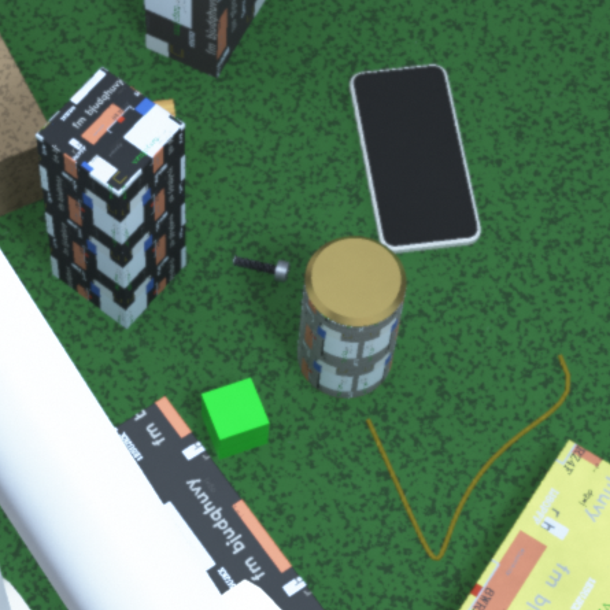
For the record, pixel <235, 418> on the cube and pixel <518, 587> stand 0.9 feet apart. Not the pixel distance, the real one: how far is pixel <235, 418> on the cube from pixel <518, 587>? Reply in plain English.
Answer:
0.9 feet, going by the figure you gave.
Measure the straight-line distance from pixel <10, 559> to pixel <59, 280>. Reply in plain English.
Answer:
It comes to 0.9 feet.
